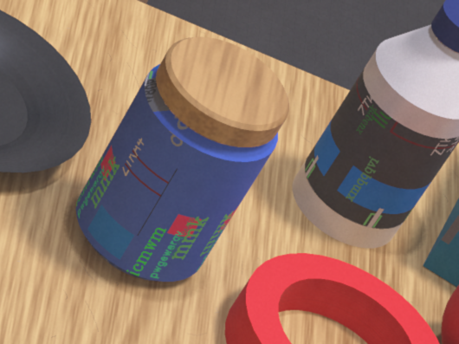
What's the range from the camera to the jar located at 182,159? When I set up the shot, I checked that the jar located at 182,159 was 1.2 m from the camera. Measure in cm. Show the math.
Depth = 120.0 cm (your figure)
There's nothing to calculate: the depth is 120.0 cm.
